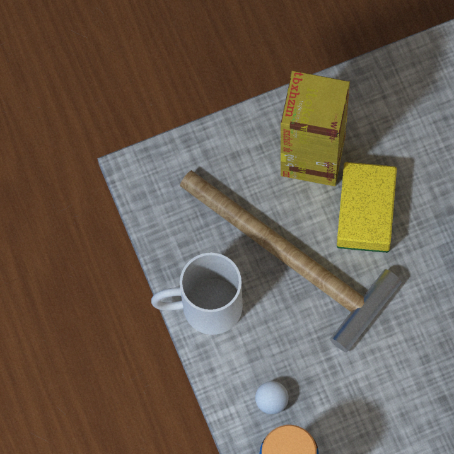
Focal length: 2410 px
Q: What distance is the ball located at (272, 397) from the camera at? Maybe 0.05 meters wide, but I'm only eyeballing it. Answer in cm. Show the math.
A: Real size ≈ 3.8 cm
Opposite edges: (255, 397), (287, 397)
Size in pixels = 287 - 255 = 32 px
Distance = focal length * real size / size in pixels = 2410 * 3.8 / 32 = 286.2 cm
